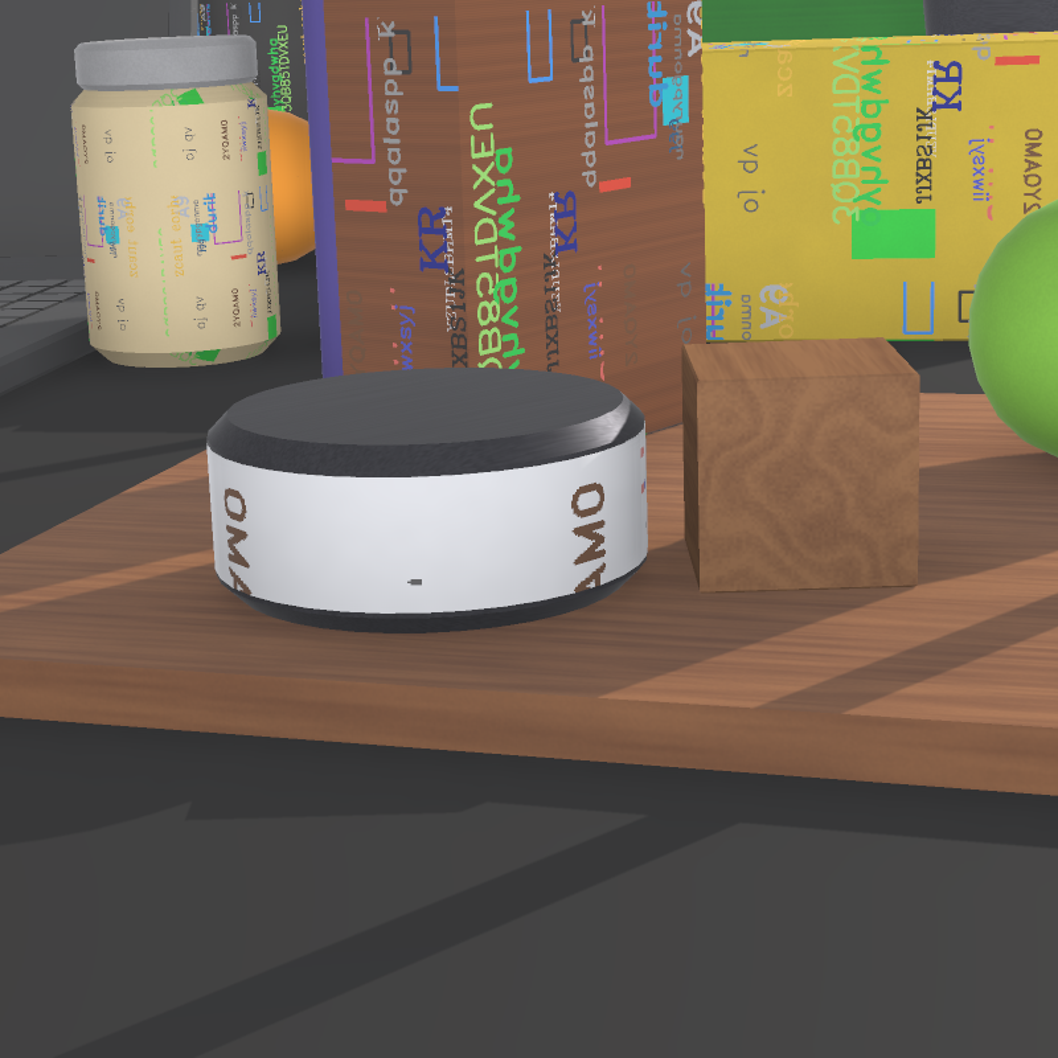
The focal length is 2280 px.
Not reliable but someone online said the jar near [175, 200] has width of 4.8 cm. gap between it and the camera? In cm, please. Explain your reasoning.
Real size ≈ 6.4 cm
Opposite edges: (79, 207), (272, 196)
Apparent size = sqrt((272 - 79)^2 + (207 - 196)^2) = 193 px
Depth = focal length * real size / apparent size = 2280 * 6.4 / 193 = 75.6 cm
